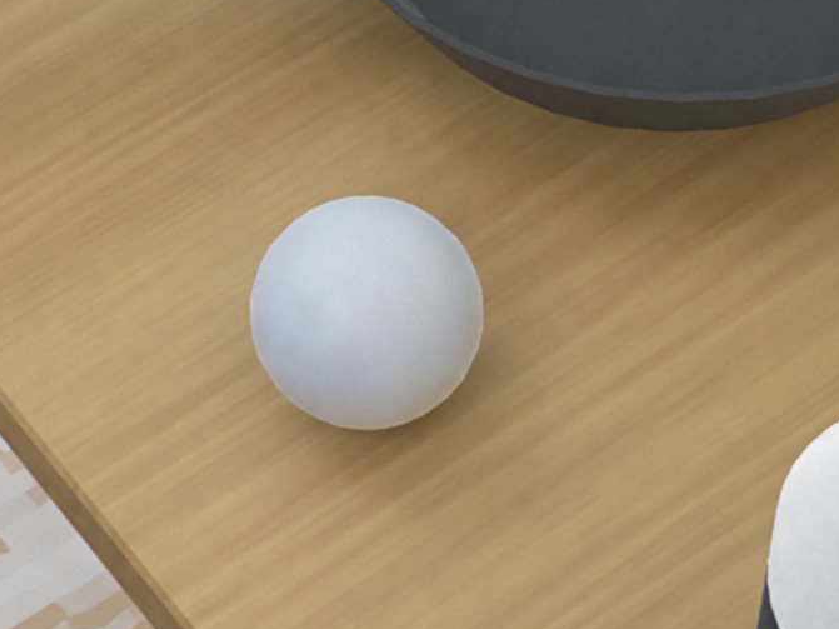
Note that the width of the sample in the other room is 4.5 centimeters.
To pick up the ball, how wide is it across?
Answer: 6.1 centimeters
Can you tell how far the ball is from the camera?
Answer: 79.1 centimeters
